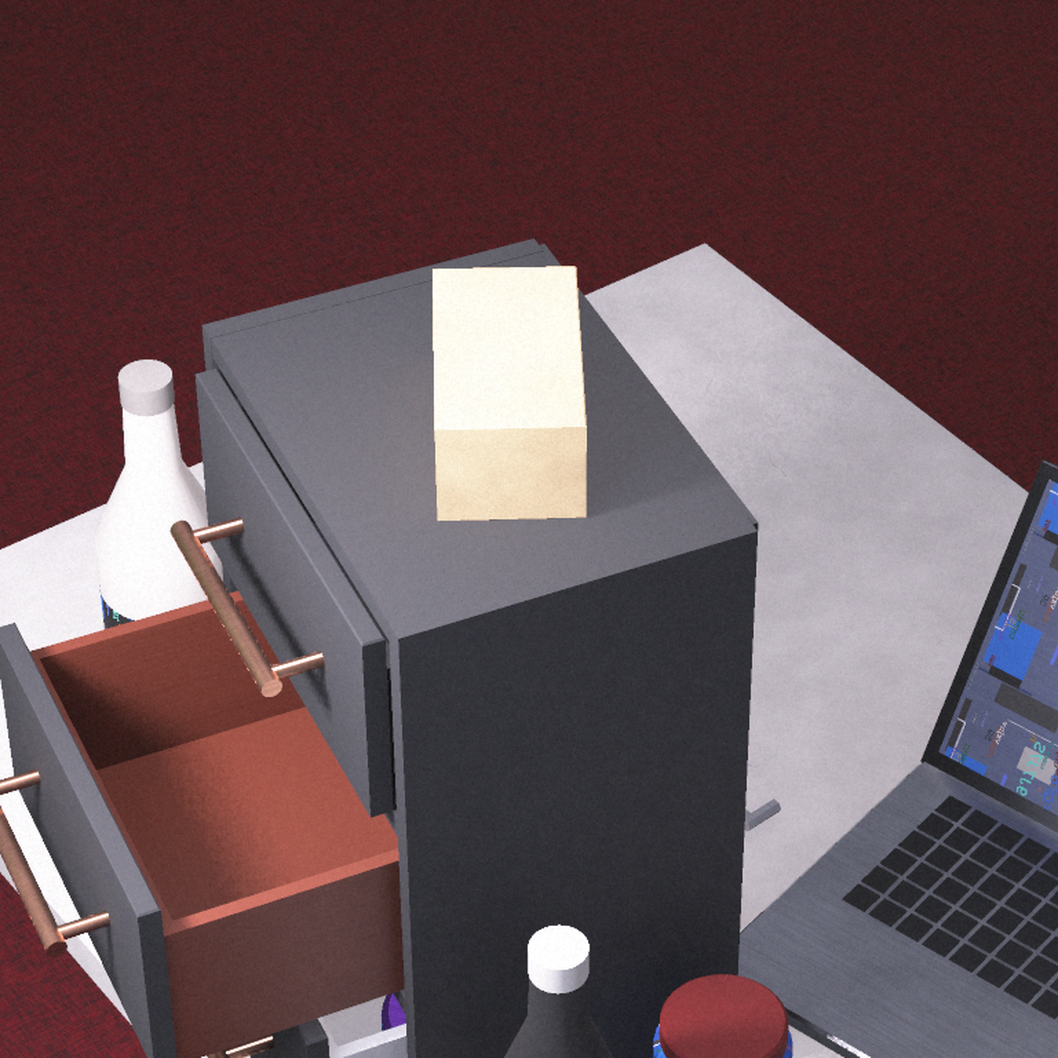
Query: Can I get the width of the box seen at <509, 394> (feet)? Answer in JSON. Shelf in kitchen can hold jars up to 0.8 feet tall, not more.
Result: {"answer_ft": 0.2}
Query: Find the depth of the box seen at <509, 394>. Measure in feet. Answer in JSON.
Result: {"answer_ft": 5.6}
